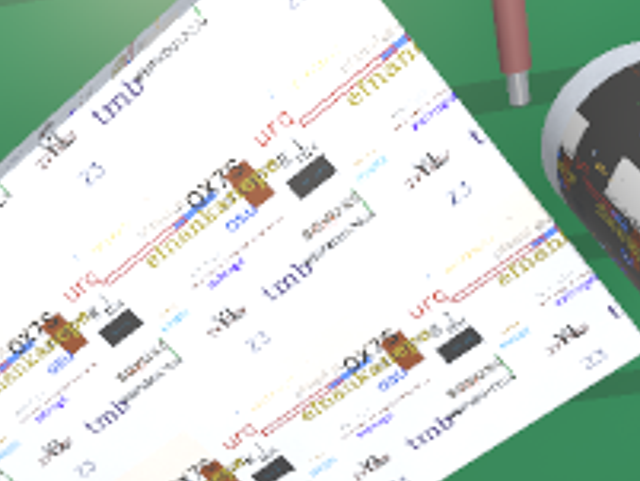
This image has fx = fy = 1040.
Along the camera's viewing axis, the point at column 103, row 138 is 11.3in out.
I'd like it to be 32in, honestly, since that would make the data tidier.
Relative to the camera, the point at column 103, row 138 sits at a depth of 11.3in.
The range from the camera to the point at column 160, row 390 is 12.8in.
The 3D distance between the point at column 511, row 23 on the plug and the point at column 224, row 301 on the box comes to 4.4in.
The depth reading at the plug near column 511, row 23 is 12in.
